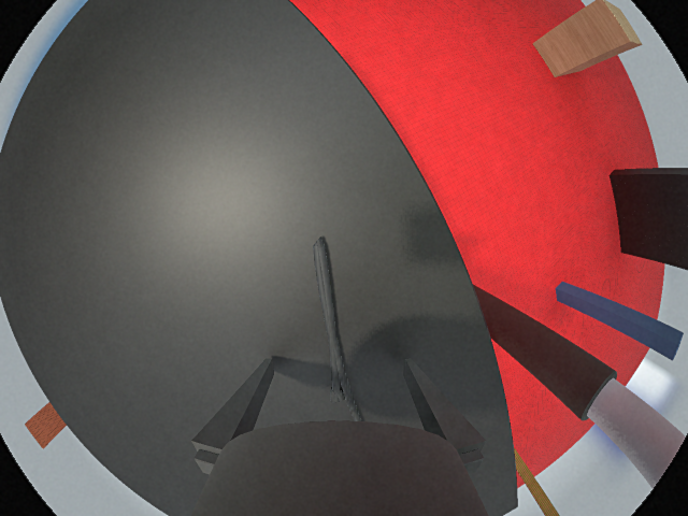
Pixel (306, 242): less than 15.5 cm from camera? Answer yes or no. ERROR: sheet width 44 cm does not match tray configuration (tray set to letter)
yes
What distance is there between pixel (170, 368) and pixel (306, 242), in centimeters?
14.6
